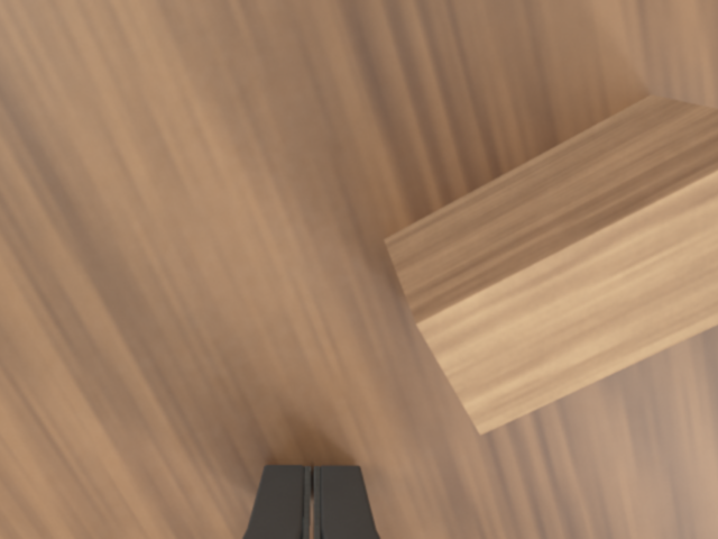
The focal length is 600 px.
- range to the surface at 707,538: 15.7 centimetres
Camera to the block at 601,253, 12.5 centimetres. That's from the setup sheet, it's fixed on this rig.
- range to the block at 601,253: 12.5 centimetres
